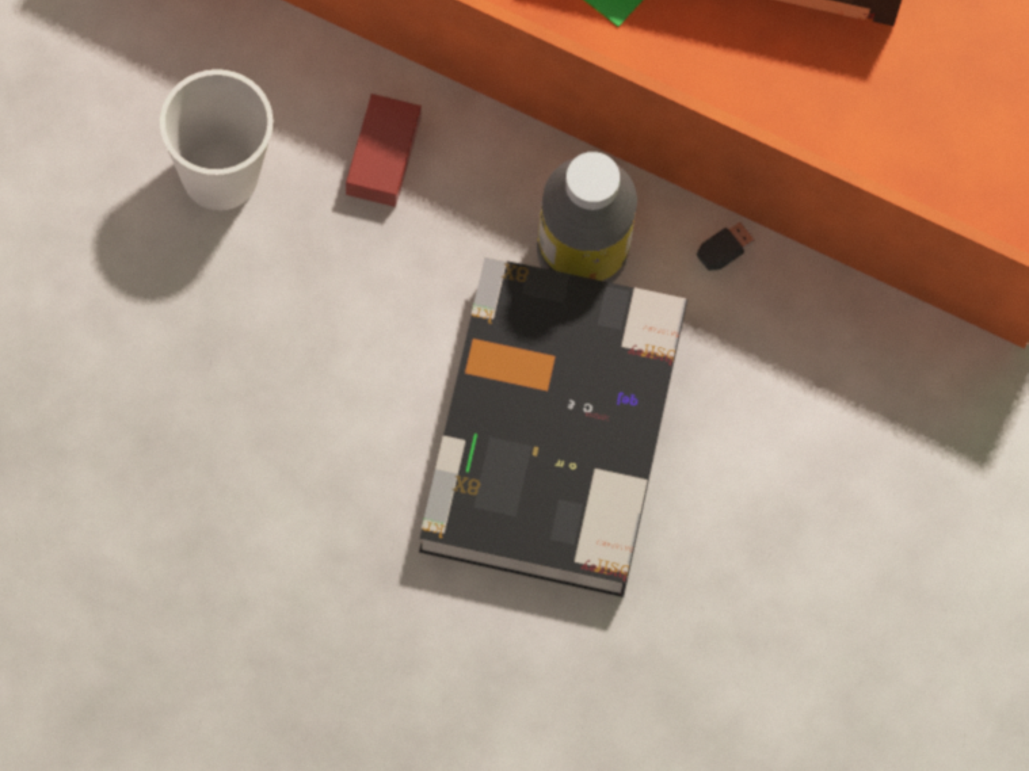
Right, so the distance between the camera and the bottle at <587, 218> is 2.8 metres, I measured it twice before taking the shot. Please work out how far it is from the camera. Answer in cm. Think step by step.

Depth: about 280.0 cm (as stated)
Answer: 280.0 cm
